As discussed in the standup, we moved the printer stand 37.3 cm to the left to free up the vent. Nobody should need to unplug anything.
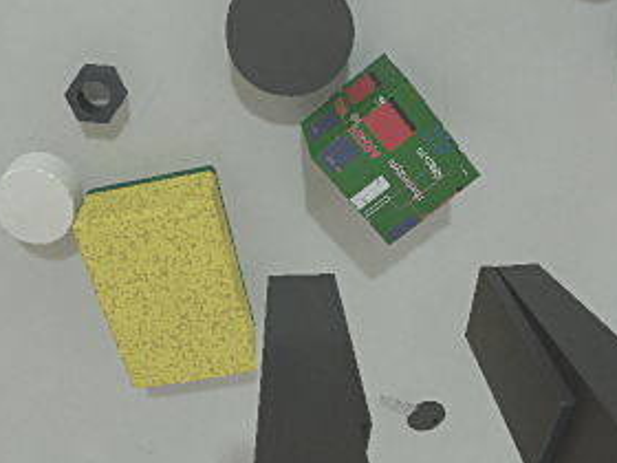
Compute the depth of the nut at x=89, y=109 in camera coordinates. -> The depth is 30.3 cm.
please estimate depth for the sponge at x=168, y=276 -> Approximately 31.7 cm.
